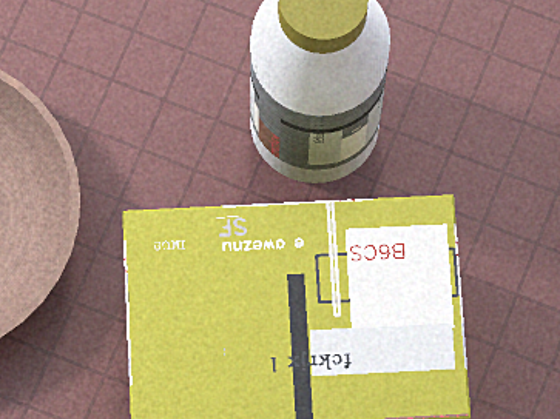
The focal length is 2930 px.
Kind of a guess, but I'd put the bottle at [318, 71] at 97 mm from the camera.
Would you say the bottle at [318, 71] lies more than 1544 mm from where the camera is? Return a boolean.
false
